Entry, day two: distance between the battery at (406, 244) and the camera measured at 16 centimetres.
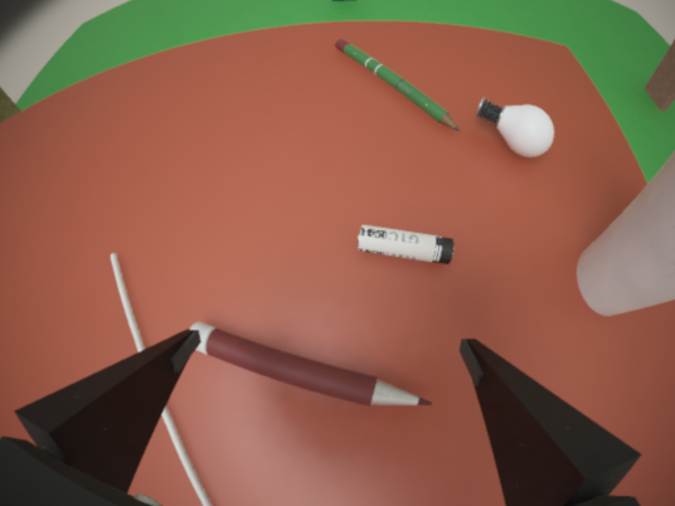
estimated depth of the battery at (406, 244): 16 centimetres
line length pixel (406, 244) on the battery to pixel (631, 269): 11.8 centimetres
